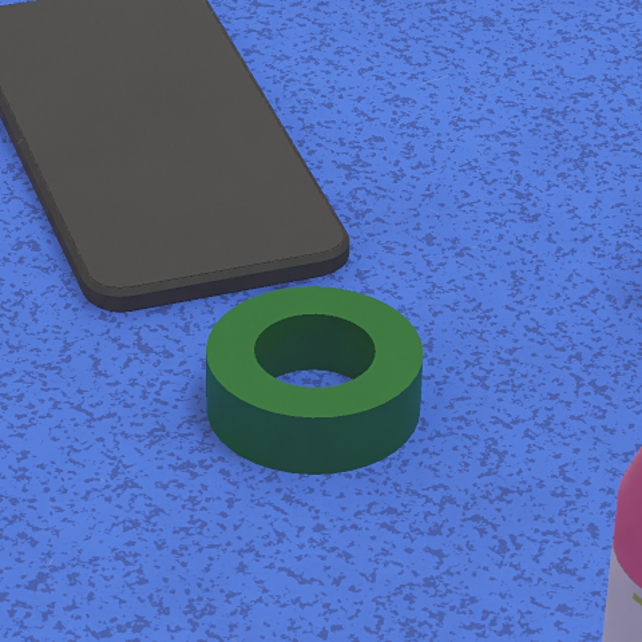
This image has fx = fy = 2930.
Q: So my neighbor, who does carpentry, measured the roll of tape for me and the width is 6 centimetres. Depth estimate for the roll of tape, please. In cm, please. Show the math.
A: True span = 6.0 cm (given)
Endpoints: (206, 380), (420, 380)
Span in pixels = 420 - 206 = 214 px
Distance from the camera = focal length · true span / span in pixels = 2930 · 6.0 / 214 = 82.1 cm
